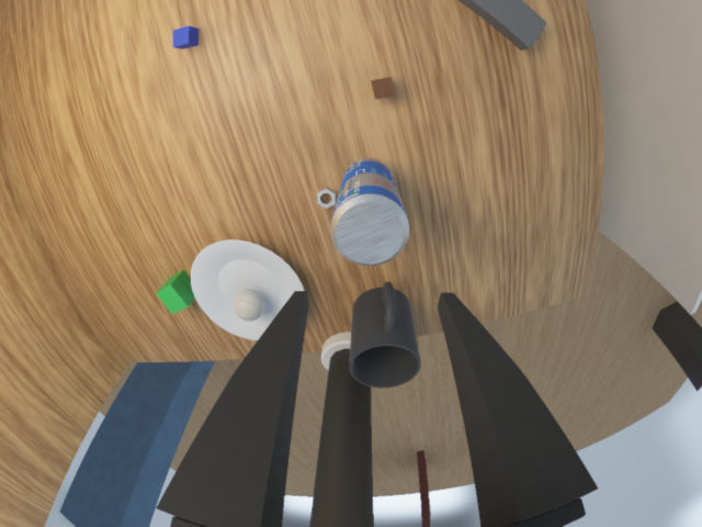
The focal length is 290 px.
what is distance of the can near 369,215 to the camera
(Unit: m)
Maybe 0.184 m.

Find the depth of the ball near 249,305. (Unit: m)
That's 0.35 m.

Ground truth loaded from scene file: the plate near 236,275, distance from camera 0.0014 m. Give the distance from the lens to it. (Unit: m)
I think there's been a mix-up: it looks like 0.372 m, not 0.0014 m.

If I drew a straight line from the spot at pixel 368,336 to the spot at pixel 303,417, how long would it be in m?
Close to 2.079 m.

